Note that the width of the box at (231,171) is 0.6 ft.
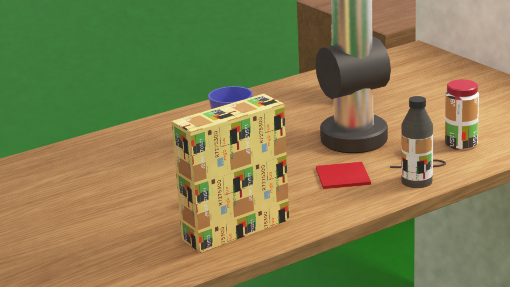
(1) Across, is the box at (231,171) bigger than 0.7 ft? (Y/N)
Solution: N
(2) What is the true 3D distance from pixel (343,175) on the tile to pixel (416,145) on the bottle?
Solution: ~0.5 ft
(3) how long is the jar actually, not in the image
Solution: ~0.4 ft
